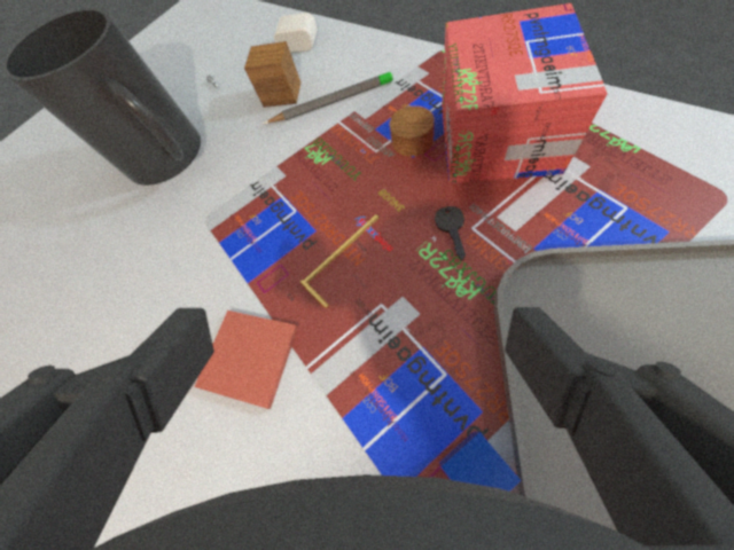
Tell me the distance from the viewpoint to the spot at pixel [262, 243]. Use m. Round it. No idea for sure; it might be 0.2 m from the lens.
Its depth is about 0.27 m.
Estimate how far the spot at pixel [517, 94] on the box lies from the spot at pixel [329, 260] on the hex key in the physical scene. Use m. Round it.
About 0.16 m apart.
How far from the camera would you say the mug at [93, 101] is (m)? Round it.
Around 0.25 m.
